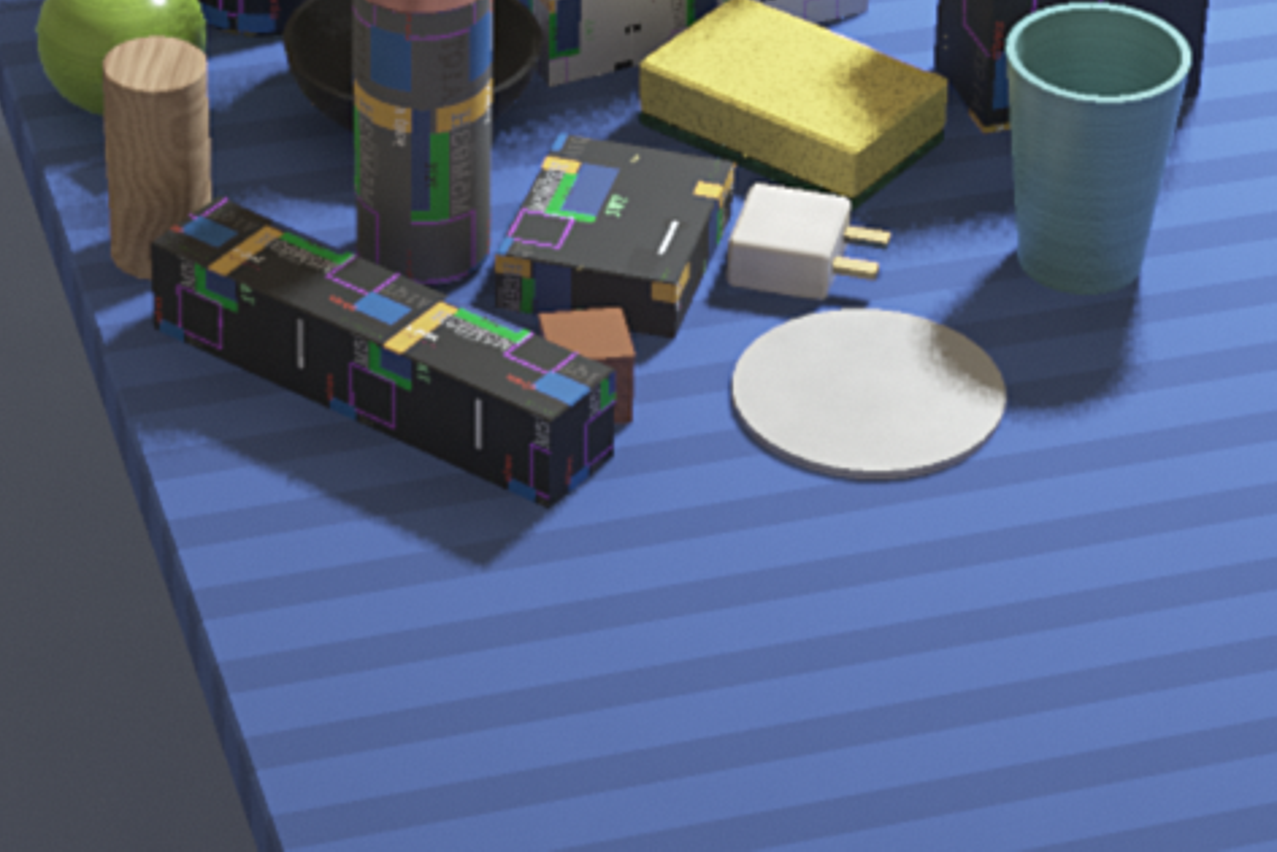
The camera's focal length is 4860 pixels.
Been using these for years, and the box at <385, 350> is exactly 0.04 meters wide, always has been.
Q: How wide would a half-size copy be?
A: 0.02 meters
